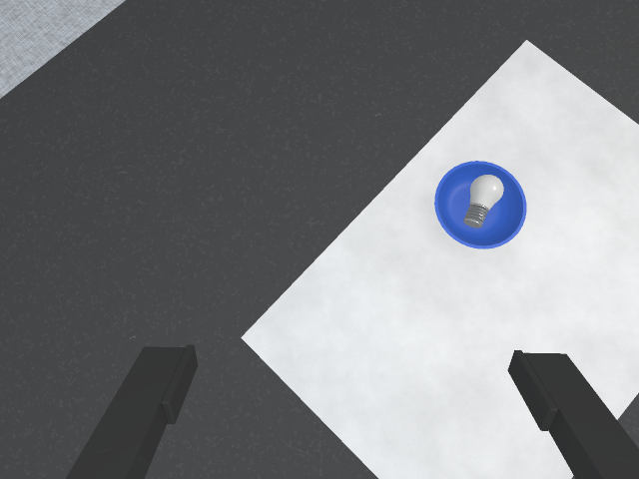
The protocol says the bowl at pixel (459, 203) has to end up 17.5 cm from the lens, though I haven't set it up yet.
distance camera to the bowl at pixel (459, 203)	35.7 cm
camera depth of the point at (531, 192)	36.1 cm
